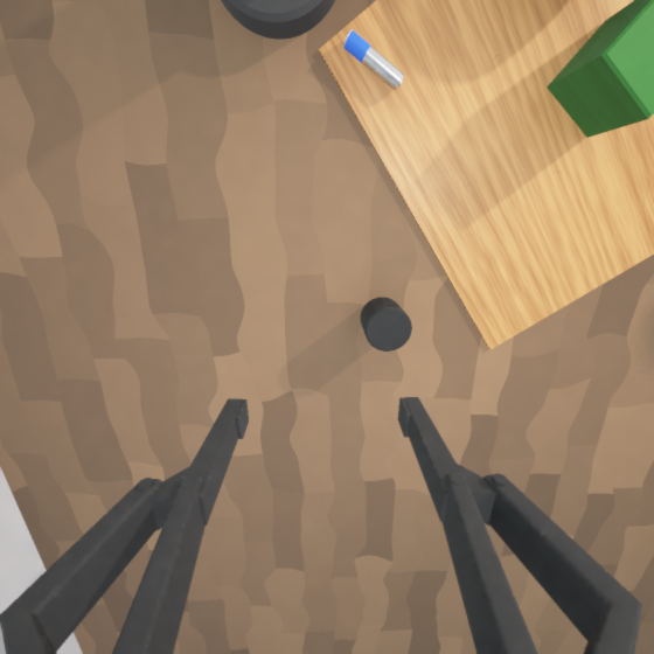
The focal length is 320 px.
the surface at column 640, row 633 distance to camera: 43.6cm
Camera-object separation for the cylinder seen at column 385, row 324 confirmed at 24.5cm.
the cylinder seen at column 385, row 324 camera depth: 24.5cm
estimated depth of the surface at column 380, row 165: 24.1cm
